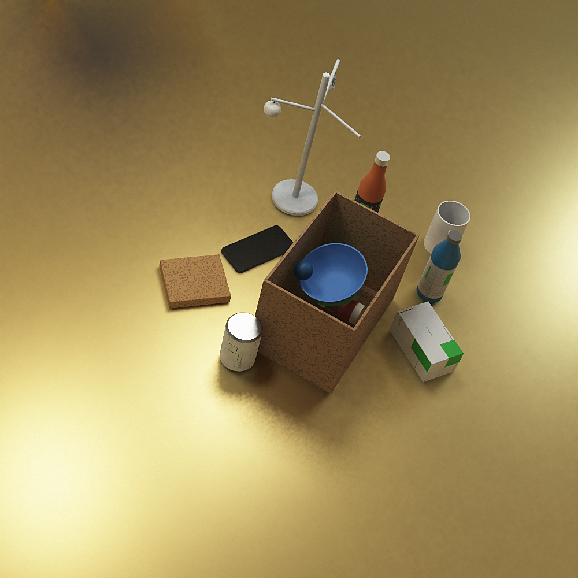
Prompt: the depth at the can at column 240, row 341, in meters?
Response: 2.02 metres

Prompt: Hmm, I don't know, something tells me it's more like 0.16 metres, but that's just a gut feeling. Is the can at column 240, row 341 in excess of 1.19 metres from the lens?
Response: Yes

